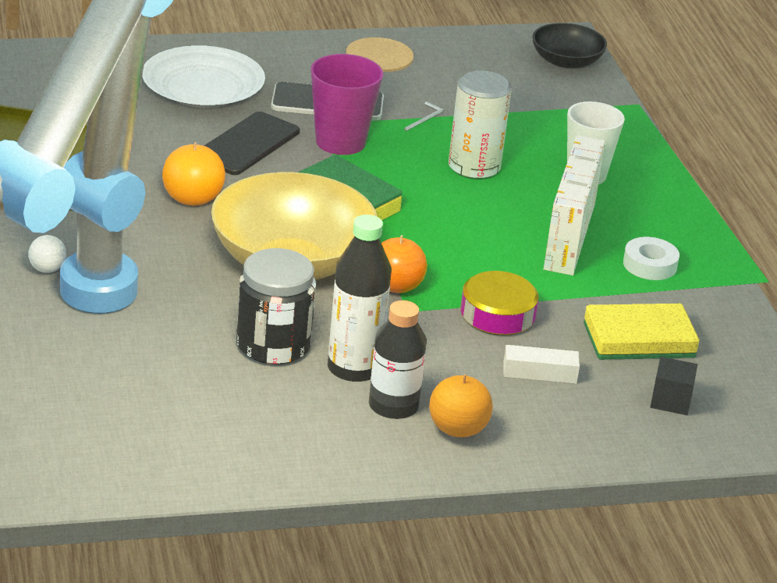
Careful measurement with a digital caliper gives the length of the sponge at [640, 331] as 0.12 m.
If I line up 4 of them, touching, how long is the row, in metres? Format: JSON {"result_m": 0.48}
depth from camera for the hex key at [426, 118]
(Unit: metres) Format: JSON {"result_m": 2.83}
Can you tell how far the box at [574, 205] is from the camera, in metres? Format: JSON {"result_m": 2.5}
